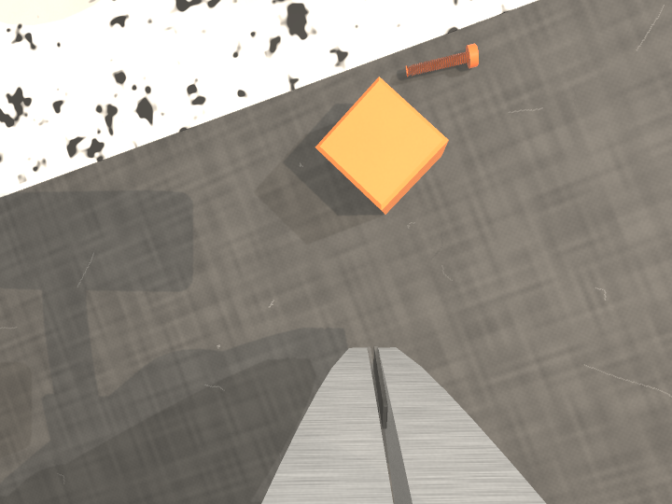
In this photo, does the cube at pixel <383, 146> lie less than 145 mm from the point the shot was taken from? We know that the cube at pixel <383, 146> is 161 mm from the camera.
No
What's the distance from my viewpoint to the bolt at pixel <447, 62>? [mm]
184 mm
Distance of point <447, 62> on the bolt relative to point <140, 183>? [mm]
151 mm
